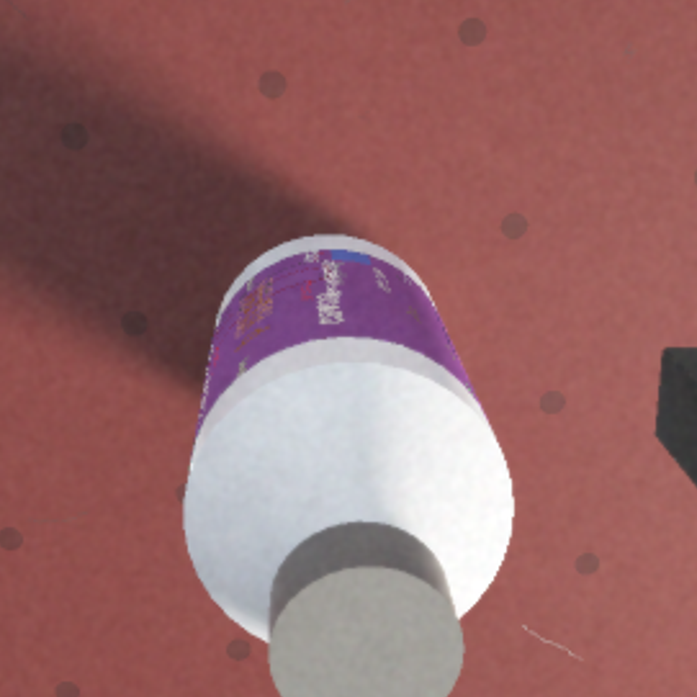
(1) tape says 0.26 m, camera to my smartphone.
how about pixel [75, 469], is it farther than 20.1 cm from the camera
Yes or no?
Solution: yes
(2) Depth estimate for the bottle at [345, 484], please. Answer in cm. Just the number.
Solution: 17.8
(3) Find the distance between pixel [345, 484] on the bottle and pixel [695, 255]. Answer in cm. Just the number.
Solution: 15.2
